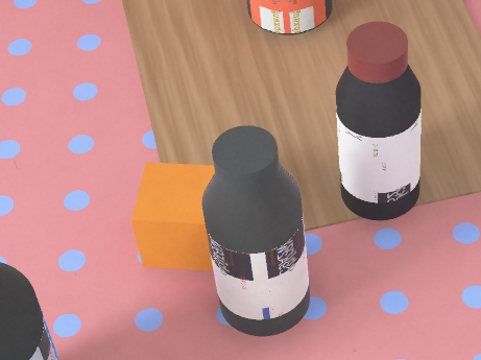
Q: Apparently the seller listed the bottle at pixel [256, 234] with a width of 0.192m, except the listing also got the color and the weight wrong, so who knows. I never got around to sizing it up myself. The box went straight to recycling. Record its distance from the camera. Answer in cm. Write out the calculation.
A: Actual size ~ 4.6 cm
Endpoints: (208, 238), (303, 222)
Size in pixels = sqrt((303 - 208)**2 + (238 - 222)**2) = 96 px
Focal length ~ 1370 px
Distance = focal length * actual size / size in pixels = 1370 * 4.6 / 96 = 65.6 cm
